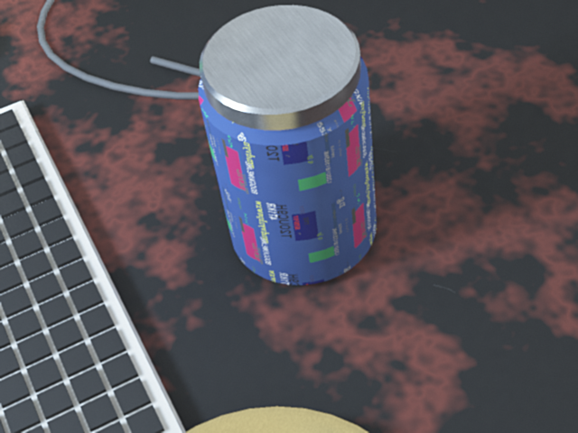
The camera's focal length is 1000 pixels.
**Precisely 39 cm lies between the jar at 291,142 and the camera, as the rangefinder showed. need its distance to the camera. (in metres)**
0.39

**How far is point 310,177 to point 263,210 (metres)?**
0.03

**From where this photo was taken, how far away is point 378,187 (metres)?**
0.501

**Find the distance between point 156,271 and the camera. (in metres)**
0.481

